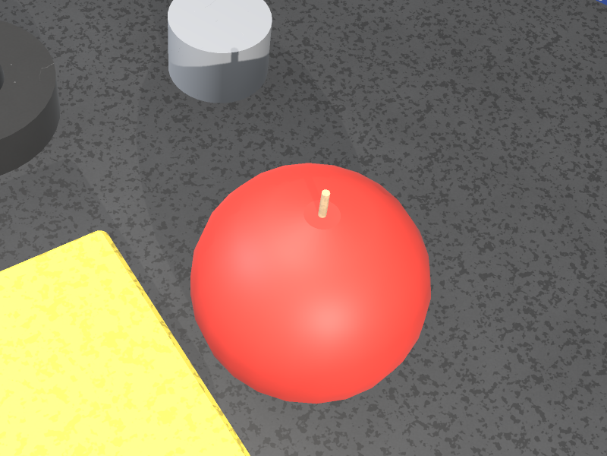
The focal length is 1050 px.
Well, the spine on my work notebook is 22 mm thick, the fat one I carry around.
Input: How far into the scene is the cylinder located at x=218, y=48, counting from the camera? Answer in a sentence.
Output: In camera coordinates, the cylinder located at x=218, y=48 has a depth of 413 mm.
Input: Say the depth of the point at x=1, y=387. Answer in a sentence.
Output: The distance between the lens and the point at x=1, y=387 is 312 mm.
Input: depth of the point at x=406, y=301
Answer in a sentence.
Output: The range from the camera to the point at x=406, y=301 is 315 mm.
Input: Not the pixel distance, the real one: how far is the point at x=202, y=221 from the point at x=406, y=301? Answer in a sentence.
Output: The distance from the point at x=202, y=221 to the point at x=406, y=301 is 109 mm.
